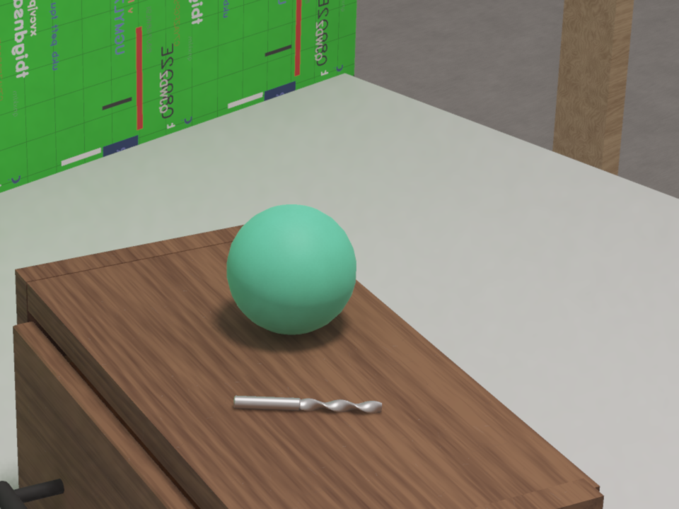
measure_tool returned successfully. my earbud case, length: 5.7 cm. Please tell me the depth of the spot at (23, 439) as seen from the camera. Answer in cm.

121

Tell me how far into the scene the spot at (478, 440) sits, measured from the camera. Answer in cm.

105.9

